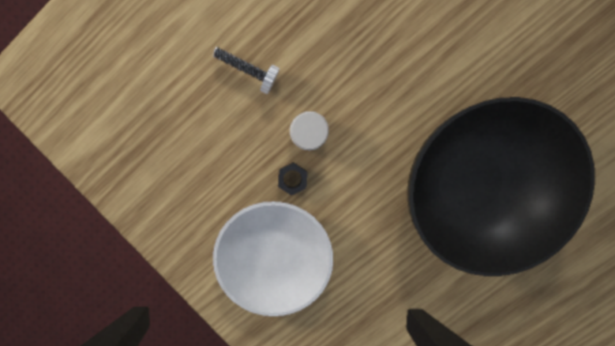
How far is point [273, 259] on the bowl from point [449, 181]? approx 0.18 m
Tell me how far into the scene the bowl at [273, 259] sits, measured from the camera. 0.35 m, roughly.
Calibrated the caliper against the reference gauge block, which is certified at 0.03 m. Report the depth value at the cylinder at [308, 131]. Roughly 0.32 m from the viewpoint.
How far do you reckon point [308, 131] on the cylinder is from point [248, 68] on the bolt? About 0.07 m apart.
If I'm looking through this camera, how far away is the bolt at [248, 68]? That's 0.32 m.
